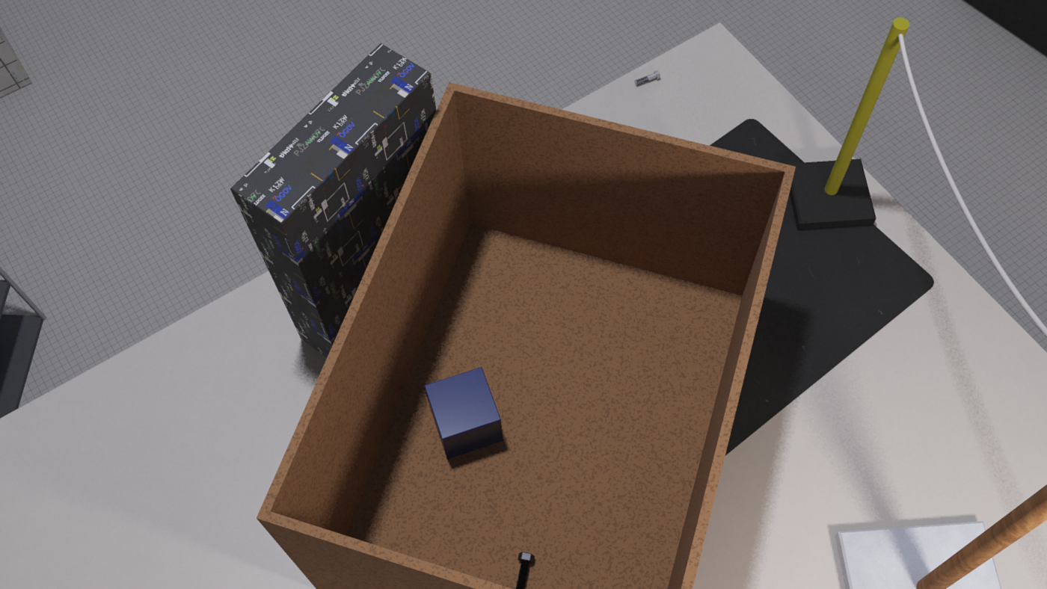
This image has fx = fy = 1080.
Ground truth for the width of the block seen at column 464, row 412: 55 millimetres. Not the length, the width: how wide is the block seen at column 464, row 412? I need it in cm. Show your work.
Physical size = 5.5 cm (given)
Answer: 5.5 cm
